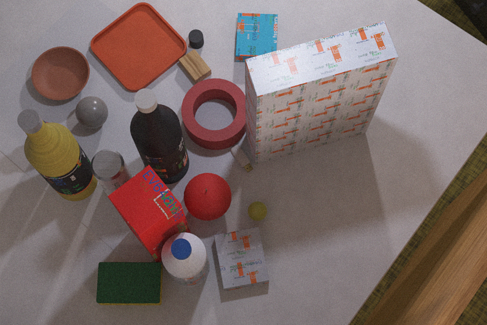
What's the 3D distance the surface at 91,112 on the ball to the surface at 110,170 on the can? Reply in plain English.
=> About 159 millimetres apart.
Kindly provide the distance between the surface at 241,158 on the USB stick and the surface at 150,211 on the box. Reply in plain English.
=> About 294 millimetres.
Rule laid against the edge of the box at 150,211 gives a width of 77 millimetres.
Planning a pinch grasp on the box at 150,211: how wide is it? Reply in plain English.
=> I'll go with the given 77 millimetres.
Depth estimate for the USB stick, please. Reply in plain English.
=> 1333 millimetres.
